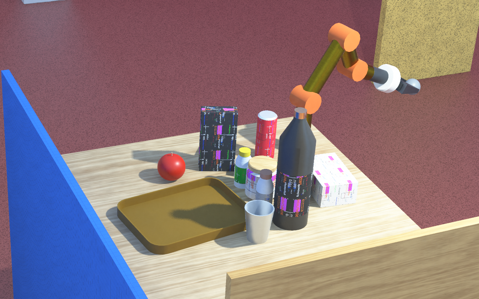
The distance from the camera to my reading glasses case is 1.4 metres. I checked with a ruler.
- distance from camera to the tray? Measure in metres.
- 2.66 metres.
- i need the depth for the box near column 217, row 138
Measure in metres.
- 2.81 metres.
